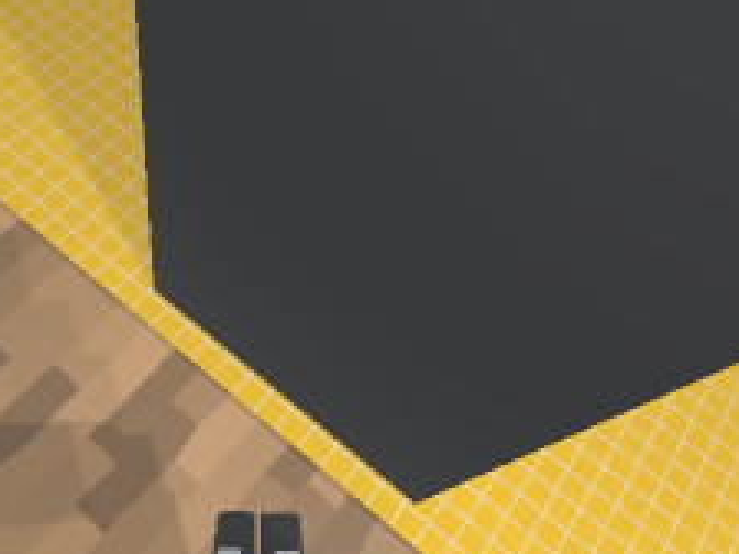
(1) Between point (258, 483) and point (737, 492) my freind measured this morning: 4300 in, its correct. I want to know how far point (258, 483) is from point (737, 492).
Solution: It looks closer to 54.3 in, so I'd double-check that 4300 in.
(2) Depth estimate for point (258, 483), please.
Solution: I'd say 6.4 in.
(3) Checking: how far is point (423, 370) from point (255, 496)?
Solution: Close to 25.1 in.
